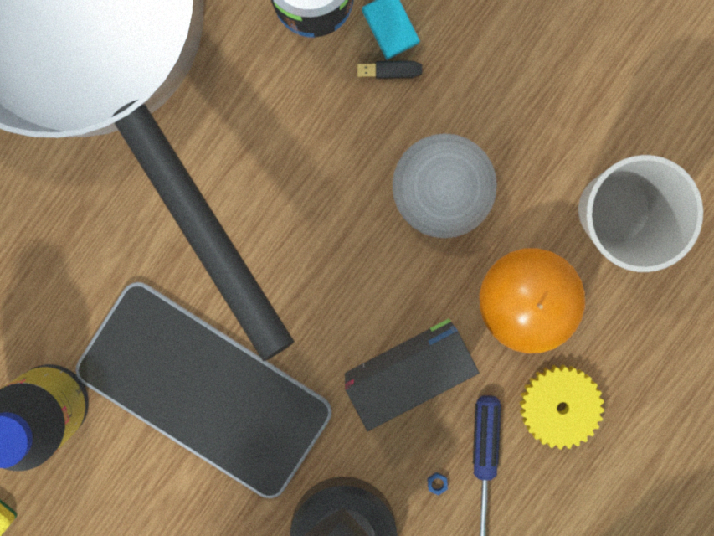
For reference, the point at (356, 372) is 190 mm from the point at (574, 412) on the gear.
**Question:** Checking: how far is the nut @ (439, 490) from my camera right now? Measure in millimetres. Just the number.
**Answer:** 1211

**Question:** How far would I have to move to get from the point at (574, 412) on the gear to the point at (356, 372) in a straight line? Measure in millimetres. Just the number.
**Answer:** 190

